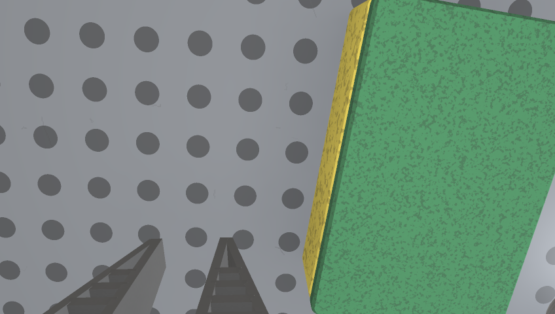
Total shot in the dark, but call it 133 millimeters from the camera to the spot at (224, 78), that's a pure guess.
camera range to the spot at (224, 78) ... 143 millimeters
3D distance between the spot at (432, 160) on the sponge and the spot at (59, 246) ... 147 millimeters
